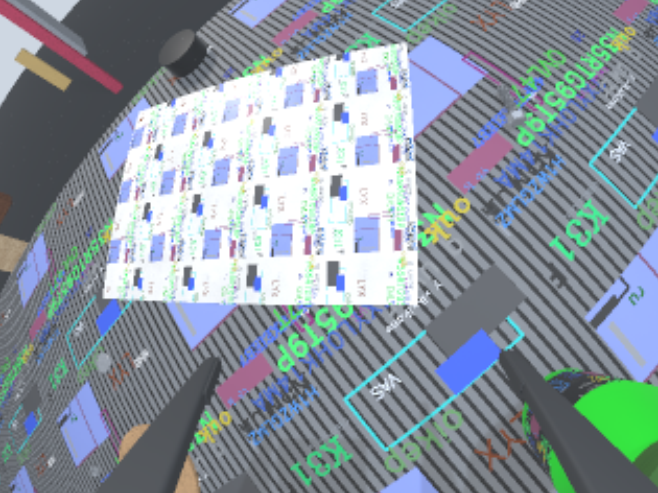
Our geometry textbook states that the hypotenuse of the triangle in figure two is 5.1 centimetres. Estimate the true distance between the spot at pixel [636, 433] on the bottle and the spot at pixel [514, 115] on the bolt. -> 20.6 centimetres.
